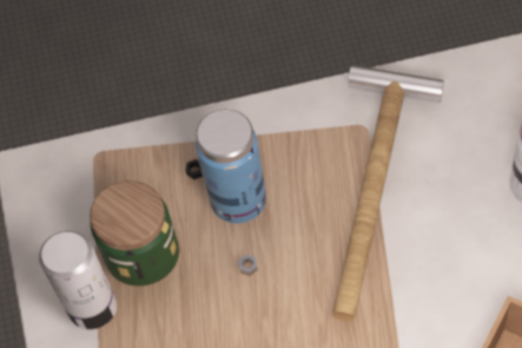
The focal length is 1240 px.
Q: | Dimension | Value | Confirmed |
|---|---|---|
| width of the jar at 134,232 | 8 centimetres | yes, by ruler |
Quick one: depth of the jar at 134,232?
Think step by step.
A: Actual size = 8.0 cm (as stated)
Opposite edges: (97, 245), (170, 221)
Size in pixels = √((170 − 97)² + (245 − 221)²) = 77 px
Distance = focal length × actual size ÷ size in pixels = 1240 × 8.0 ÷ 77 = 128.8 cm
